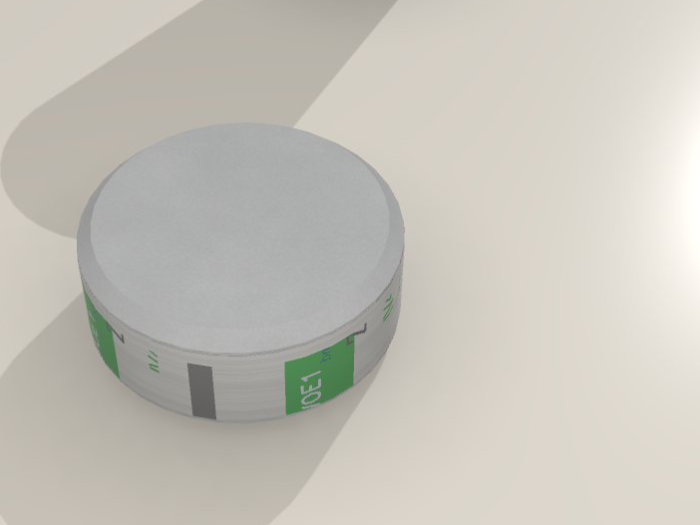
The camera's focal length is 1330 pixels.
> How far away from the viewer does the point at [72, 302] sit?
369 millimeters
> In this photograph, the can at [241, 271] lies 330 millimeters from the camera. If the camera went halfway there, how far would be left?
165 millimeters
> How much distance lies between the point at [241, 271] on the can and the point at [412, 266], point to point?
68 millimeters
